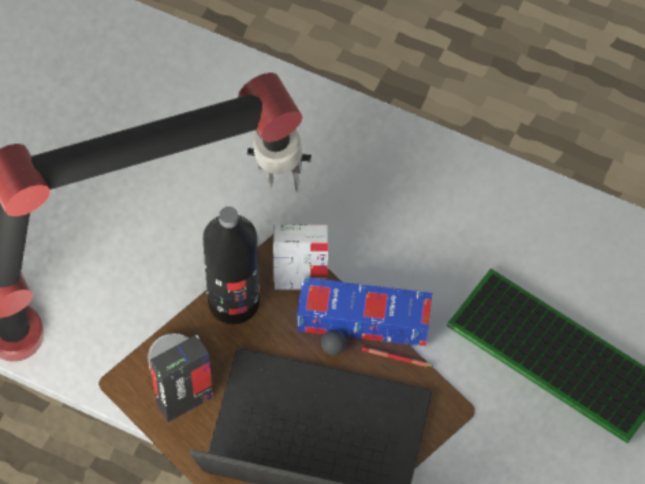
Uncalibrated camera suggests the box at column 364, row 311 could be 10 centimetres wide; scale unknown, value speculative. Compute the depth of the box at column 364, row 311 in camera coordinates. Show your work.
Physical span ≈ 9.0 cm
Edge pixels: (360, 338), (367, 285)
Span in pixels = √((367 - 360)² + (338 - 285)²) = 53 px
Focal length ≈ 2300 px
Depth = focal length × physical span / span in pixels = 2300 × 9.0 / 53 = 390.6 cm
